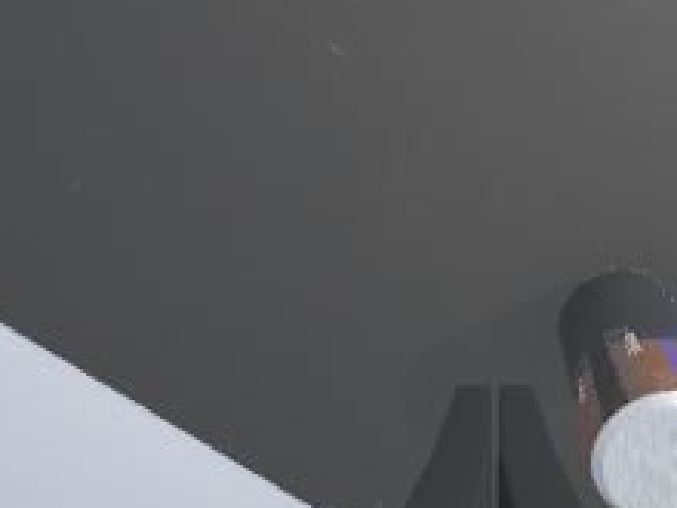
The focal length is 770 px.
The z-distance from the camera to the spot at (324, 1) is 37 centimetres.
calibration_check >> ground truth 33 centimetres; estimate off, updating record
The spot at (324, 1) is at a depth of 33 centimetres.
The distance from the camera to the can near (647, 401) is 26.7 centimetres.
